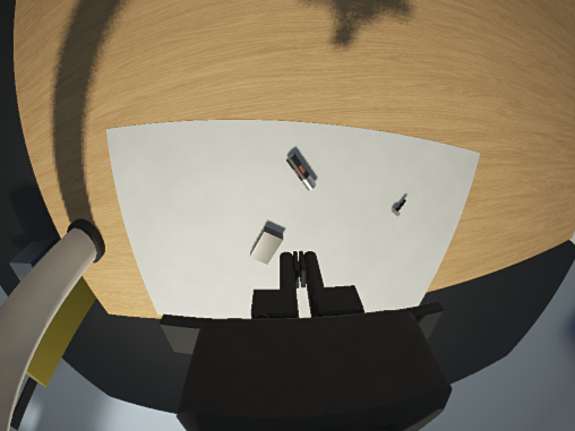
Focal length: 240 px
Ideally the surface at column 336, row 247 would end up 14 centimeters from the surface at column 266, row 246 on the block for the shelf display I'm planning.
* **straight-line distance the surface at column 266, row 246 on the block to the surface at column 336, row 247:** 11 centimeters.
